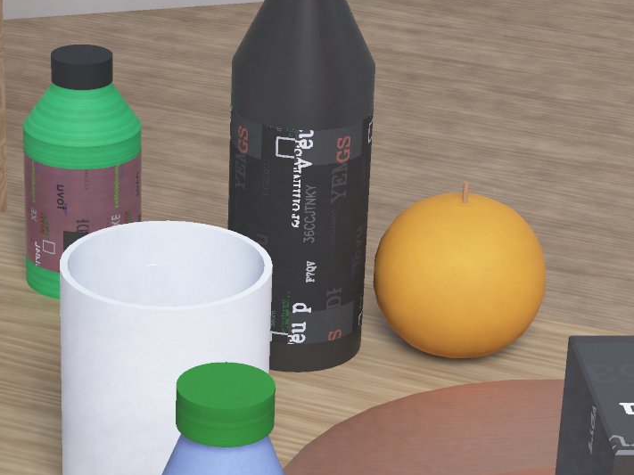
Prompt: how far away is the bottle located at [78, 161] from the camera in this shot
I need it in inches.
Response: roughly 39.6 inches

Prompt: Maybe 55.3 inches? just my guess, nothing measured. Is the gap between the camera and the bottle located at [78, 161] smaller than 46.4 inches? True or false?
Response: true

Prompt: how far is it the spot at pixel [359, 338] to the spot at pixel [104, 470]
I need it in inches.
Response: roughly 8.6 inches

